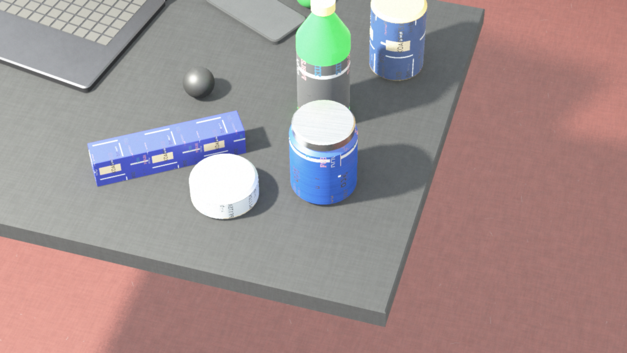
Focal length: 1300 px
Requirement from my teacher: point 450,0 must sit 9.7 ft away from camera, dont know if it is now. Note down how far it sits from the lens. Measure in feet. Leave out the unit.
11
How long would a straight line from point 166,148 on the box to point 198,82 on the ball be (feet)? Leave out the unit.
0.4
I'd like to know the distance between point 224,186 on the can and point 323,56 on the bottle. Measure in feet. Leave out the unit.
0.7
